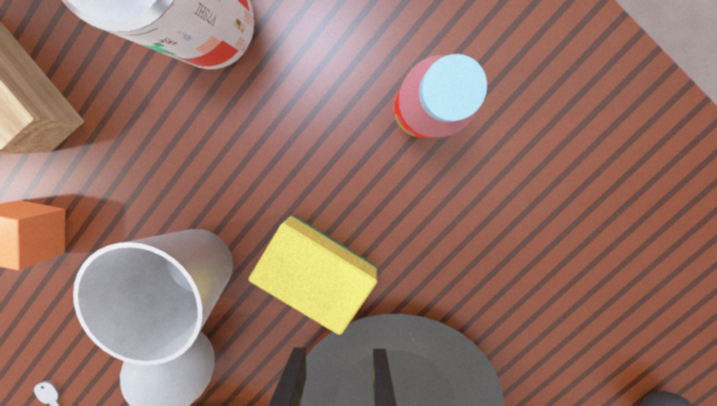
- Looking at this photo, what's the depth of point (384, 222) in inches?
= 11.9
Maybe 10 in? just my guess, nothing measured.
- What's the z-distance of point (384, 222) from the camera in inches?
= 11.9
